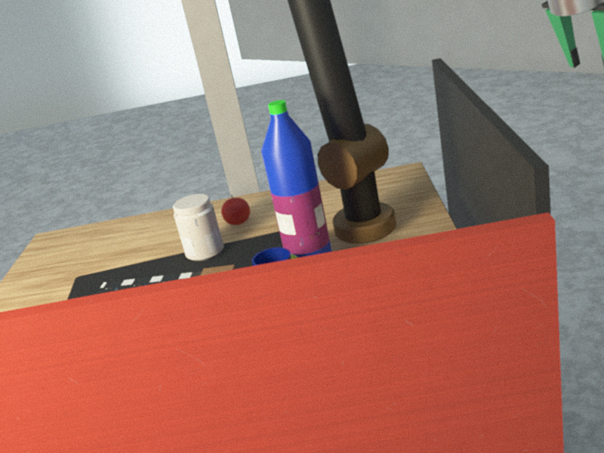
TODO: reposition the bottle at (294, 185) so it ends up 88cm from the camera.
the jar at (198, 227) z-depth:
136cm
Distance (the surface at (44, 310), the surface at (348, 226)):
68.1cm
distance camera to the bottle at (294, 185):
119.5cm
